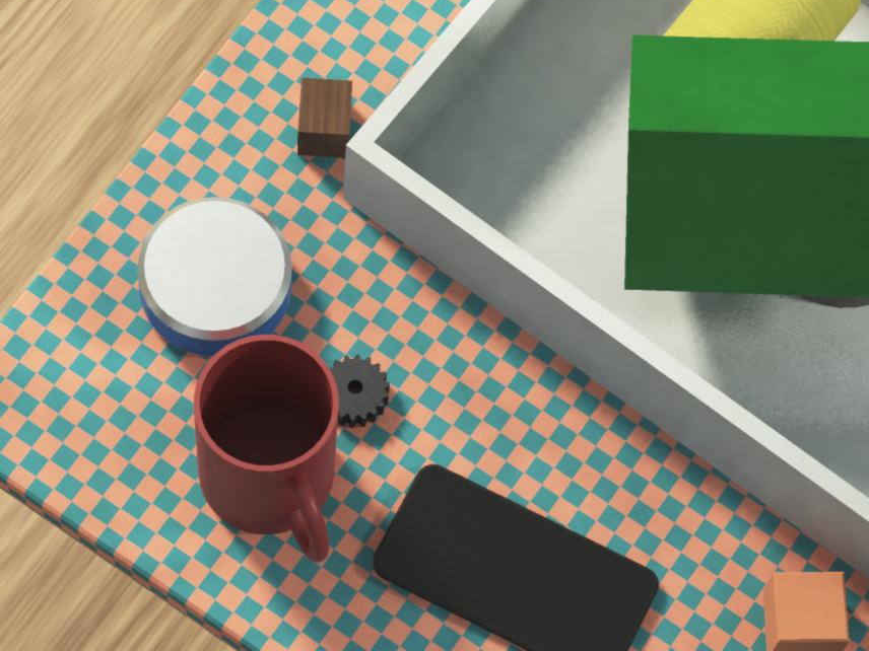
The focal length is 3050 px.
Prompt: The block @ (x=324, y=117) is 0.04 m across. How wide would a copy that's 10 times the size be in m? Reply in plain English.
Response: That comes to 0.4 m.

